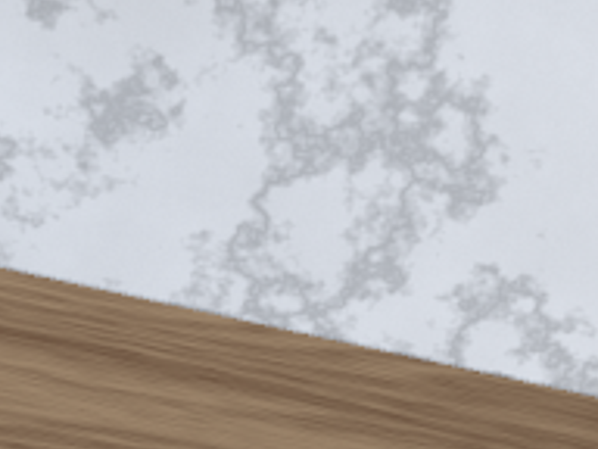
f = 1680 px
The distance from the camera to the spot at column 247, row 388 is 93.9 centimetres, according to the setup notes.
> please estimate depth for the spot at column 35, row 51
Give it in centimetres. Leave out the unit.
26.3
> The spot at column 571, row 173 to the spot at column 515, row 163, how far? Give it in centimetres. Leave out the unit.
0.9
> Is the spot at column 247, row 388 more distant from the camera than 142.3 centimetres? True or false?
false
